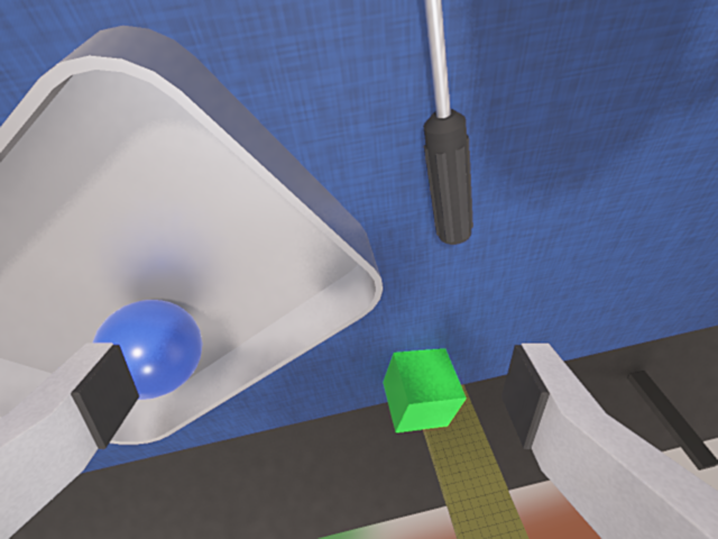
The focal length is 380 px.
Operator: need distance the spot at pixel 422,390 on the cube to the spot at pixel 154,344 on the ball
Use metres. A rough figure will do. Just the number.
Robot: 0.14
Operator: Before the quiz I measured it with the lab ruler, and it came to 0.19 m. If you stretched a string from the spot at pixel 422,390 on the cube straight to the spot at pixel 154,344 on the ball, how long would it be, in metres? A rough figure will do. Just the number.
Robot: 0.19
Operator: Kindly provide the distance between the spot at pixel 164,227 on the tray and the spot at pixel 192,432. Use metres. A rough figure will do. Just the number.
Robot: 0.24
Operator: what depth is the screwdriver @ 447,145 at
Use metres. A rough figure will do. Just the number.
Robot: 0.17
